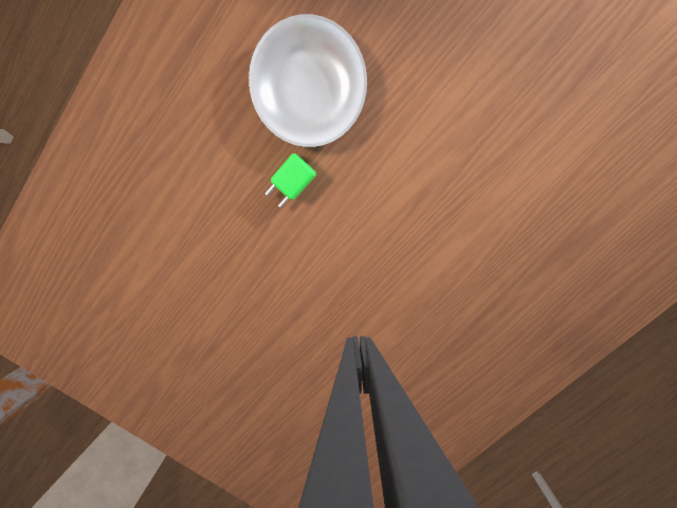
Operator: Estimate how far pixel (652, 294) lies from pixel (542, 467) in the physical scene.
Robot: Approximately 187 centimeters.
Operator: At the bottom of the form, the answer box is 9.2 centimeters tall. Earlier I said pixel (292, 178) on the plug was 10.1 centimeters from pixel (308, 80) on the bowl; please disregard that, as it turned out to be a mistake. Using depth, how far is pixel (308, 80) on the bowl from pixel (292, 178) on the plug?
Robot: Approximately 9.9 centimeters.
